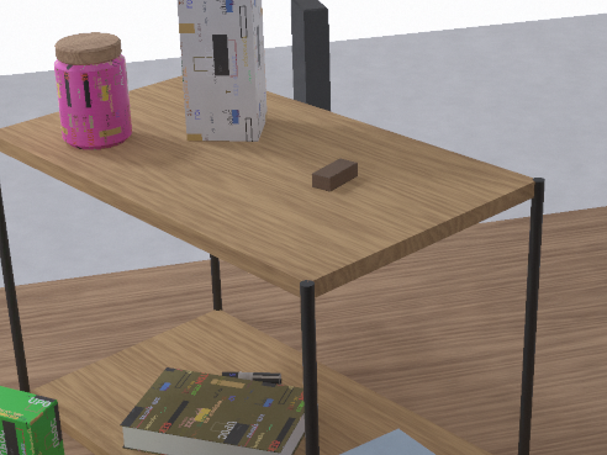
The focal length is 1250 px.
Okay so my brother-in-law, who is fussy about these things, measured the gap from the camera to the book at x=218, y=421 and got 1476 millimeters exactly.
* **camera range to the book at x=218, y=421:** 1476 millimeters
